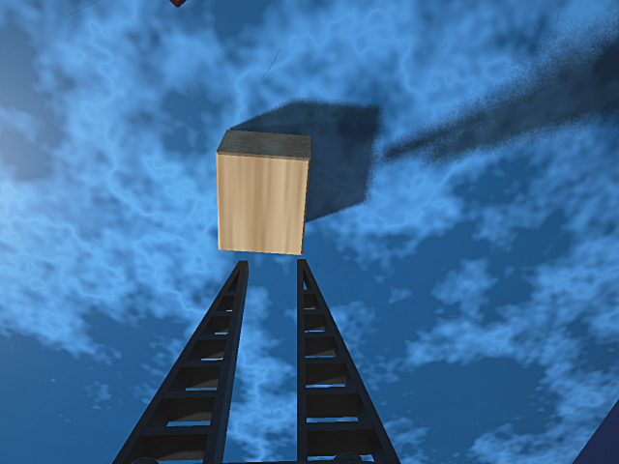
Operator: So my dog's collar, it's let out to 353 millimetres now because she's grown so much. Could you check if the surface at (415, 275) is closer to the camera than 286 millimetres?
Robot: Yes.
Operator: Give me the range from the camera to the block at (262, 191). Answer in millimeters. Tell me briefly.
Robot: Estimated at 165 millimetres.
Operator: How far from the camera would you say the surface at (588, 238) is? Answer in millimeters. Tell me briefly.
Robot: 205 millimetres.
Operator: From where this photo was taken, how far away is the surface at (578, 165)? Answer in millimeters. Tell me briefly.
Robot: Depth: 188 millimetres.
